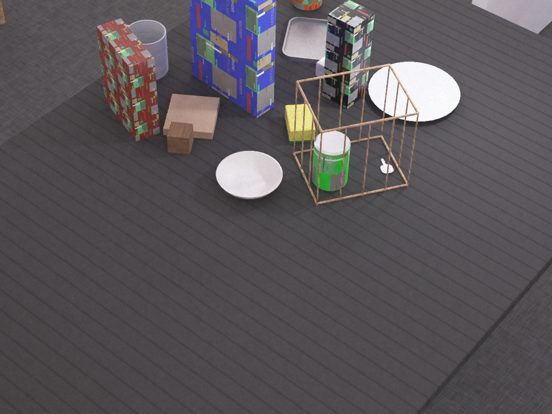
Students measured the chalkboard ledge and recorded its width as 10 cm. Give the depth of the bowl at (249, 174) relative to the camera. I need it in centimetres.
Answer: 234 cm
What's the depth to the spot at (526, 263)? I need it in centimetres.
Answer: 219 cm
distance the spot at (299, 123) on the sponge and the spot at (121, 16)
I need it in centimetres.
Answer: 180 cm
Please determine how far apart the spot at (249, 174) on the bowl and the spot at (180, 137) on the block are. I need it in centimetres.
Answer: 17 cm
